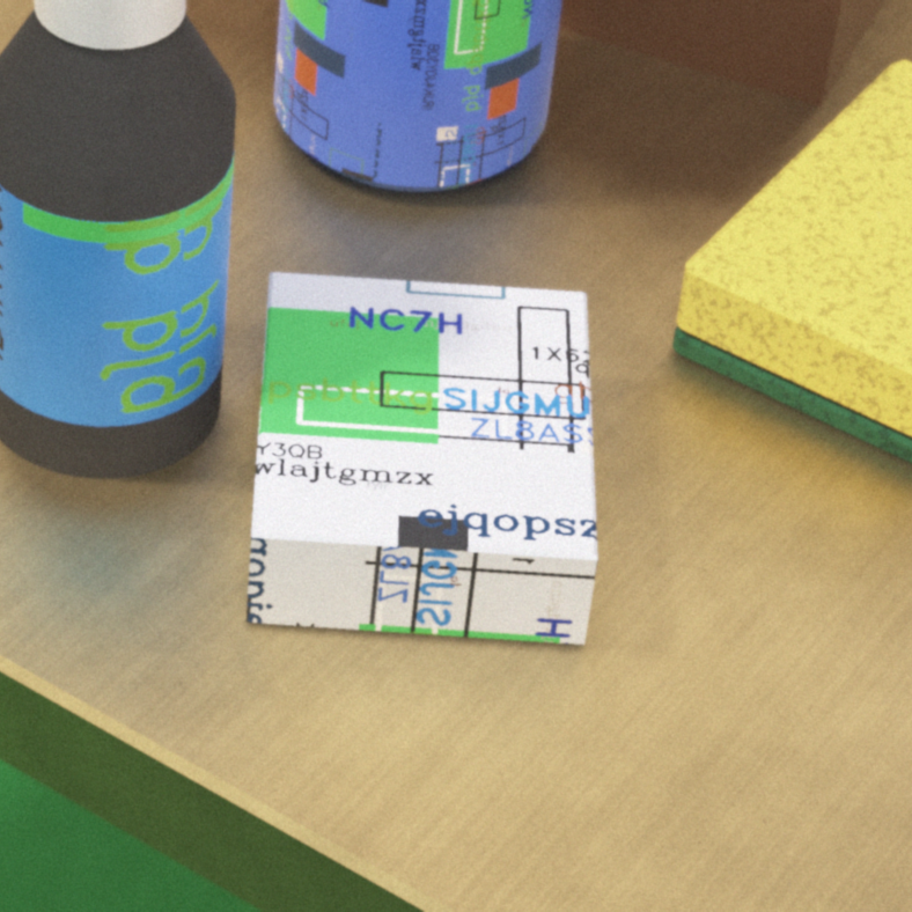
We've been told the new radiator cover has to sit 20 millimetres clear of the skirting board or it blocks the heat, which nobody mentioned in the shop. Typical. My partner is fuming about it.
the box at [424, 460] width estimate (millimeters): 69
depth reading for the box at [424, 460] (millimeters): 688
